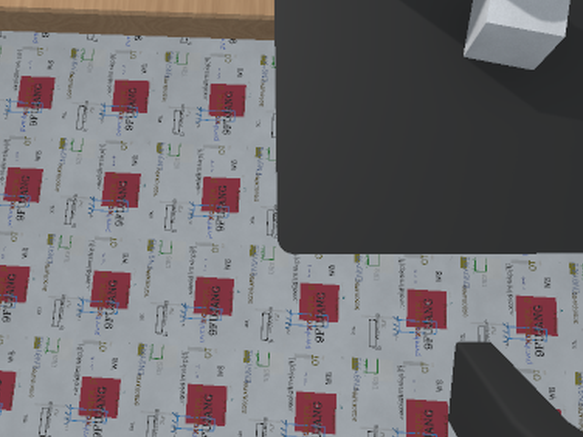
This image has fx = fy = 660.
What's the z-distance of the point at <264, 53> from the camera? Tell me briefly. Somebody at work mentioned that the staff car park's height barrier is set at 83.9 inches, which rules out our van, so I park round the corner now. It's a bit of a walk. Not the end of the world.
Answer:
48.5 inches from the camera.
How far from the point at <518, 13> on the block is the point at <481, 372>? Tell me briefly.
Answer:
Roughly 11 inches in a straight line.
